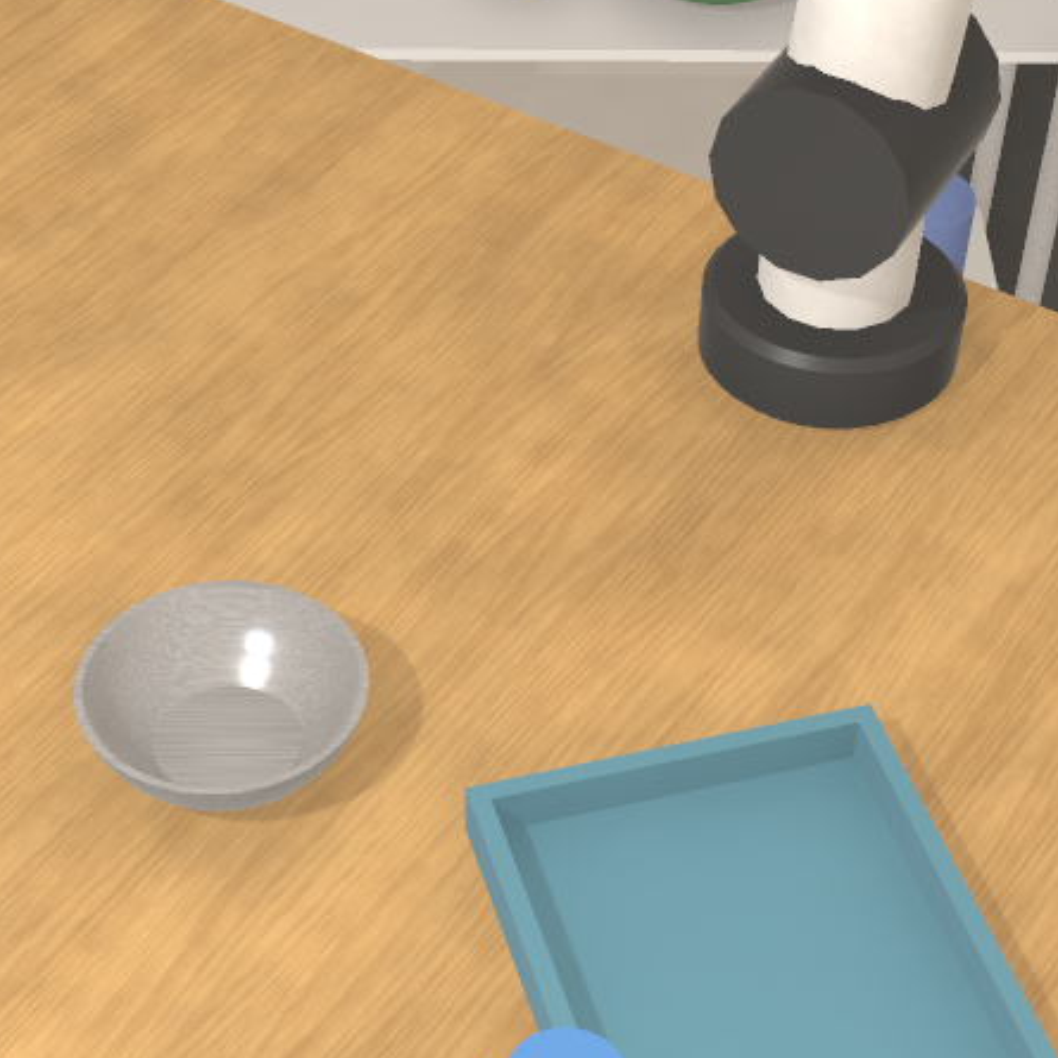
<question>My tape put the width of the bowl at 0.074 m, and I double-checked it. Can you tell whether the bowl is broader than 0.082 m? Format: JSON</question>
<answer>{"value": false}</answer>
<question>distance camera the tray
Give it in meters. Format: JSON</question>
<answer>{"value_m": 0.587}</answer>
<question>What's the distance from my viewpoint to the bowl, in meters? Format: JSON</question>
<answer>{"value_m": 0.656}</answer>
